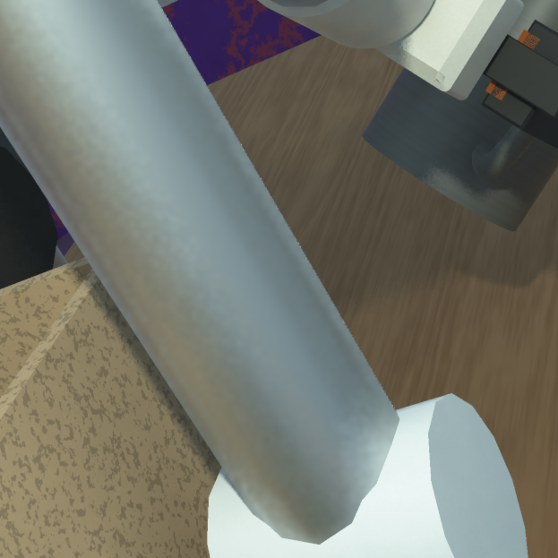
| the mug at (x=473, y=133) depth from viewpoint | 61cm |
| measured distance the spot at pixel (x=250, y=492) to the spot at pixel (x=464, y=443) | 5cm |
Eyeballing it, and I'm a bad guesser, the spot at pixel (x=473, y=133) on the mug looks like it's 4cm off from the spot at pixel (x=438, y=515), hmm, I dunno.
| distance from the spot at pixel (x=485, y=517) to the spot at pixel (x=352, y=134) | 79cm |
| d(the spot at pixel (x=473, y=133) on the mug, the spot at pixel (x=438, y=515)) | 30cm |
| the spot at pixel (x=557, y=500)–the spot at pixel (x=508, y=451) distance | 5cm |
